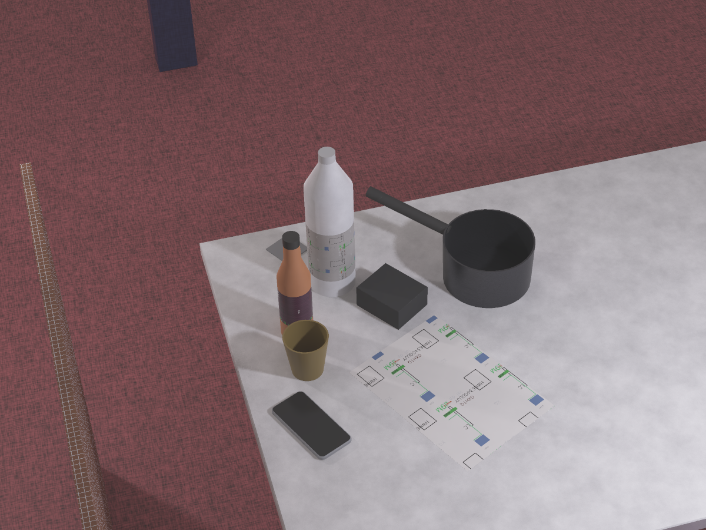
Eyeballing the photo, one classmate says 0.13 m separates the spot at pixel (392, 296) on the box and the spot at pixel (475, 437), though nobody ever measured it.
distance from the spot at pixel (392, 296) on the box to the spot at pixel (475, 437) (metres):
0.33
